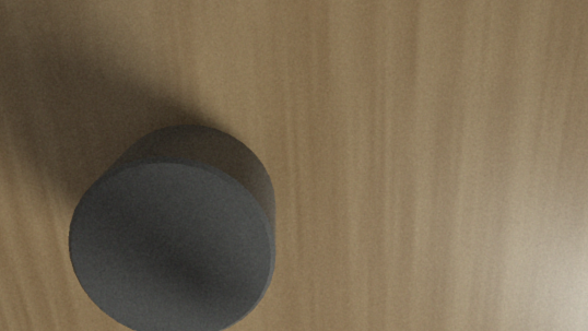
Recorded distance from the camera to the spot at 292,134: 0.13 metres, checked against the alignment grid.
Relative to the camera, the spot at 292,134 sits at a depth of 0.13 metres.
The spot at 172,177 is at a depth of 0.101 metres.
